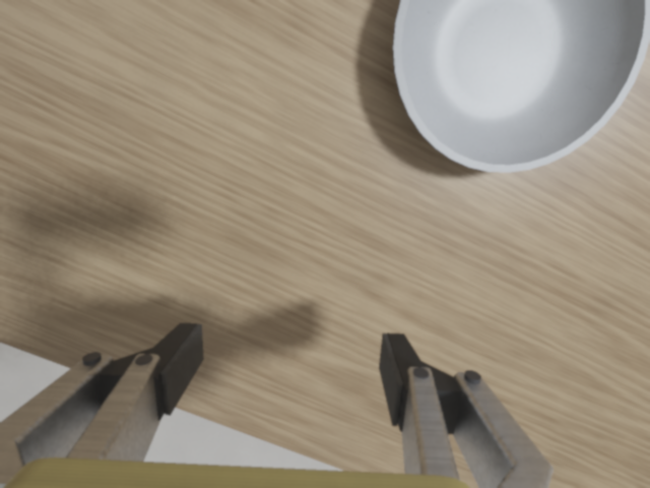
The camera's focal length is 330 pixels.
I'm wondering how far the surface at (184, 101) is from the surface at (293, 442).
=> 19.9 centimeters
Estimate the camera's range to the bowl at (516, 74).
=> 14.5 centimeters
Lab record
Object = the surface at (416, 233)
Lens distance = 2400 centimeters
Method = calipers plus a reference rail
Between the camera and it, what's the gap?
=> About 16.8 centimeters, going by the photo. Is 2400 centimeters a typo?
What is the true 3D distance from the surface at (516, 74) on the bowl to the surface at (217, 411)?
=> 23.3 centimeters
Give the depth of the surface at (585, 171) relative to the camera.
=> 16.1 centimeters
